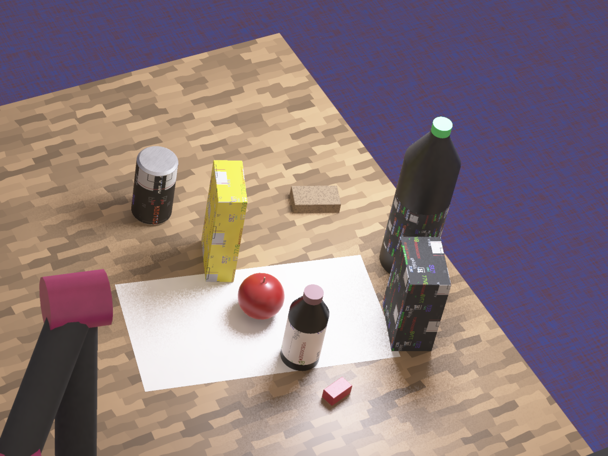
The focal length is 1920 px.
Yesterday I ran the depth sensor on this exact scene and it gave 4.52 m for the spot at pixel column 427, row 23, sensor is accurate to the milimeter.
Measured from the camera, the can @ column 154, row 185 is 2.79 m away.
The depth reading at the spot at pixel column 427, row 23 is 4.52 m.
